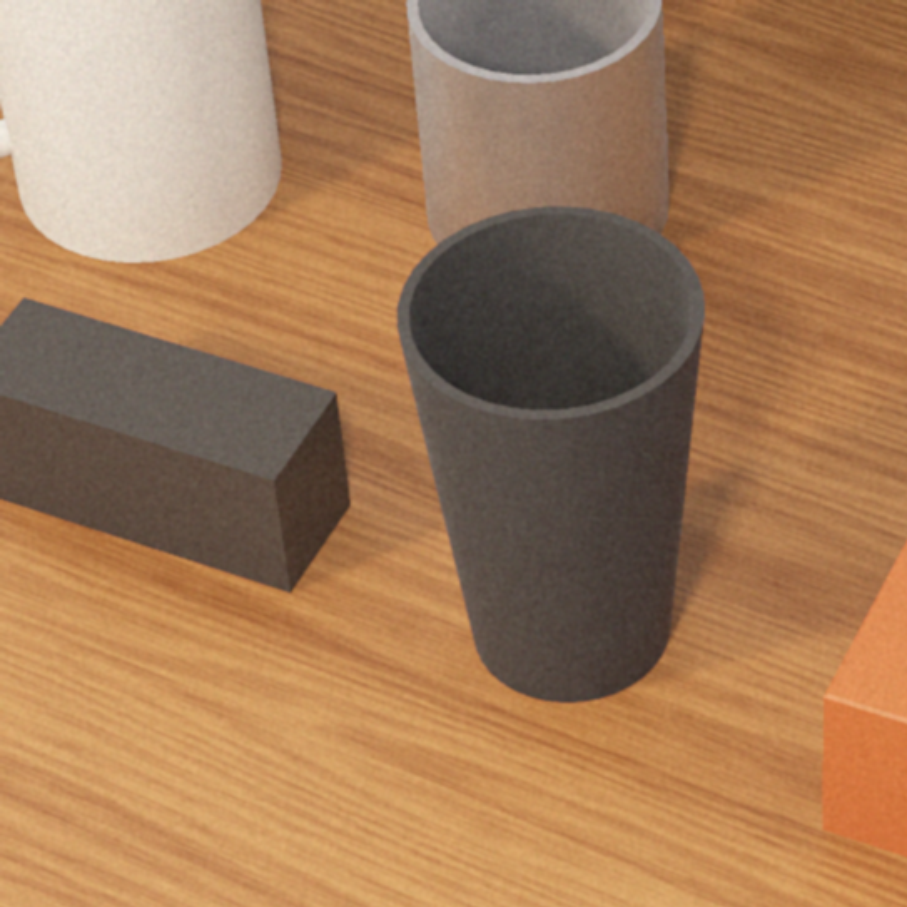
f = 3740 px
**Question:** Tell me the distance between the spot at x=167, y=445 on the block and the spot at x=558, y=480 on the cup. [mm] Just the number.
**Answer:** 131

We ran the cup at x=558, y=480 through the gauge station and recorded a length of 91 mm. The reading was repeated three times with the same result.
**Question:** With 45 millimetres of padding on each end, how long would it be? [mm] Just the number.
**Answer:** 181

